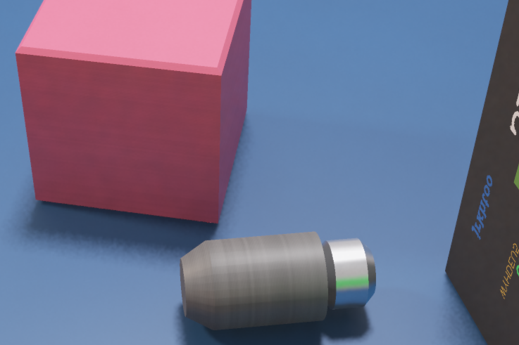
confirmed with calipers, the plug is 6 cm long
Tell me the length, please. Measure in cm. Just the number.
6
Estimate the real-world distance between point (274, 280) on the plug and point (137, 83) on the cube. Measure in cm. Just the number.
8
